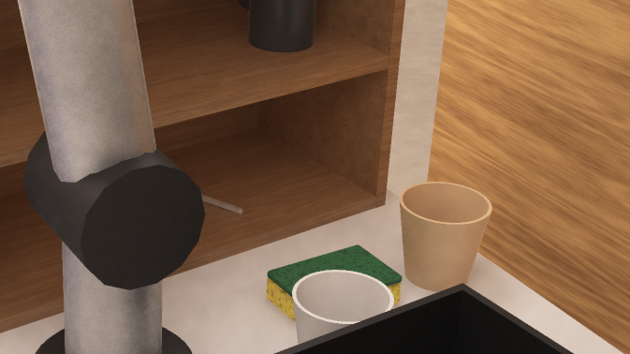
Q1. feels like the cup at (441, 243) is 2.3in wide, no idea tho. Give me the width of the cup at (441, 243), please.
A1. Around 2.8in.

